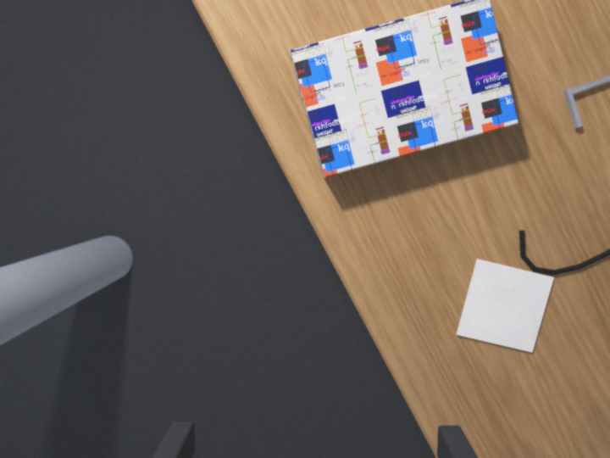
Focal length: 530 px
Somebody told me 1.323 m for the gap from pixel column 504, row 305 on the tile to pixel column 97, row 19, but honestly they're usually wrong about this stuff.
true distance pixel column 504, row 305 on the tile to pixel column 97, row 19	0.961 m.
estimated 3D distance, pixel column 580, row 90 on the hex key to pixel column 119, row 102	0.89 m.
